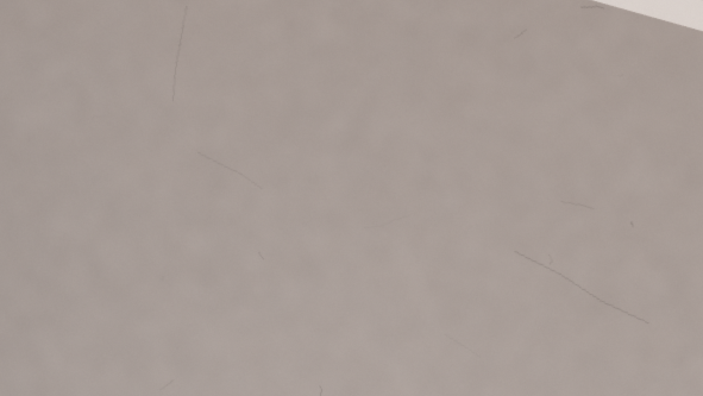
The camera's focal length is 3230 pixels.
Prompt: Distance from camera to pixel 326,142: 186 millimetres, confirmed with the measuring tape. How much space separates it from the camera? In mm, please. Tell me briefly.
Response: Relative to the camera, pixel 326,142 sits at a depth of 186 millimetres.

